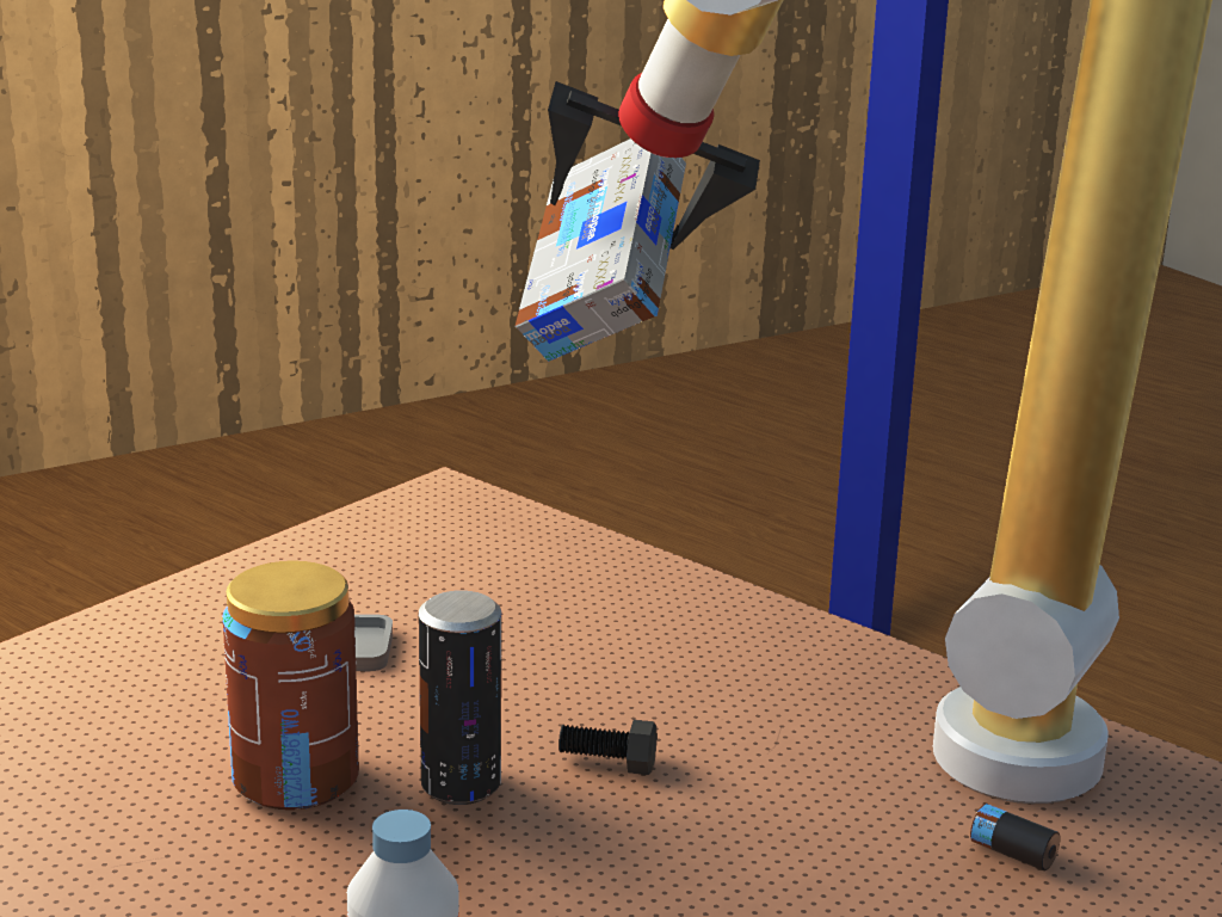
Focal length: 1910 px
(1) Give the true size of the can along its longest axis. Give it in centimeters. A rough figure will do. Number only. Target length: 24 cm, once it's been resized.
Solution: 14
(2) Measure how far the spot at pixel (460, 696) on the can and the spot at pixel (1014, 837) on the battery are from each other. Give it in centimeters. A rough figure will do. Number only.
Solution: 36
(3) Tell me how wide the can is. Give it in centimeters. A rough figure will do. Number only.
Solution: 5
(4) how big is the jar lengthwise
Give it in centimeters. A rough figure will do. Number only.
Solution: 16
